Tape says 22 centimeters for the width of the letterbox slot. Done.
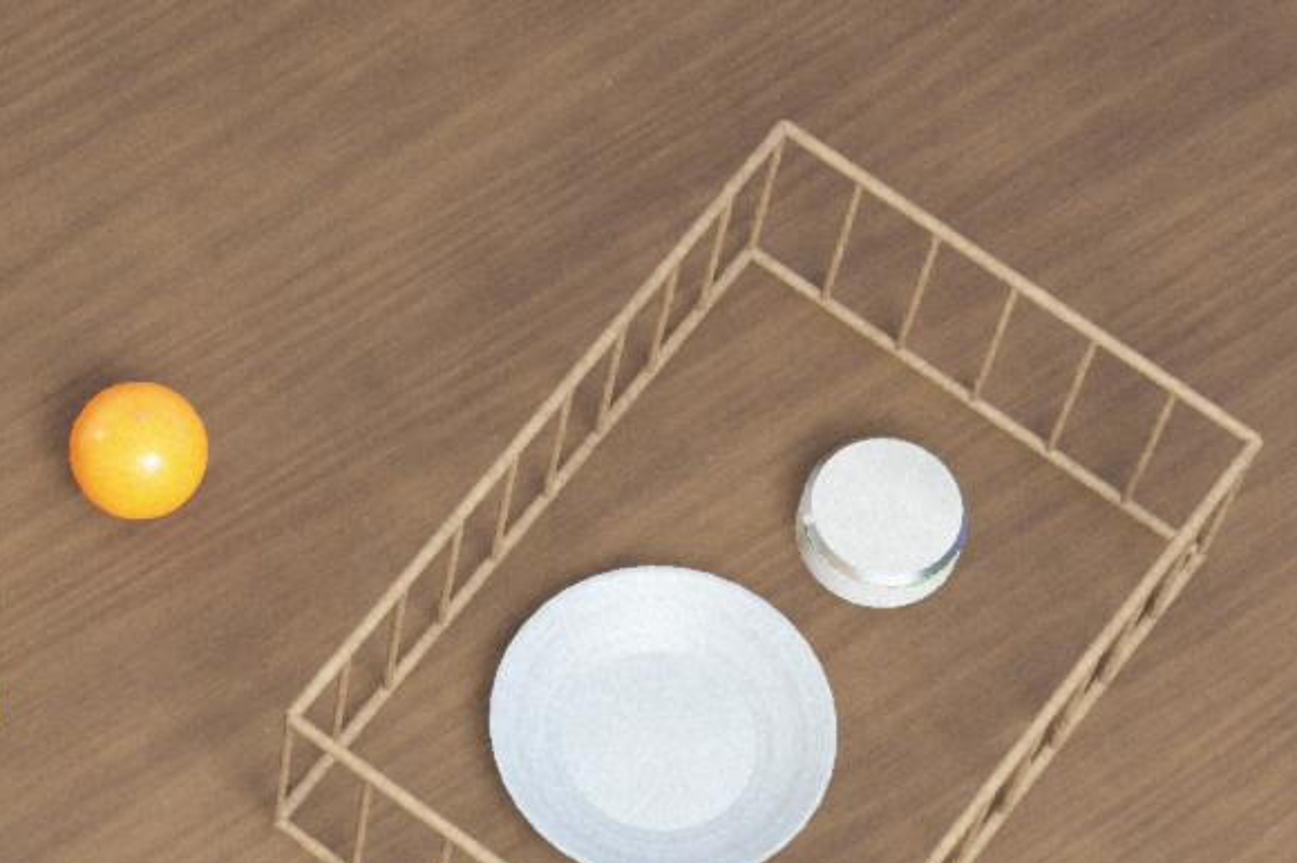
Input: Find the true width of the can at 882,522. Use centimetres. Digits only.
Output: 8
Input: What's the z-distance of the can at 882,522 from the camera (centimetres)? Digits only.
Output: 259
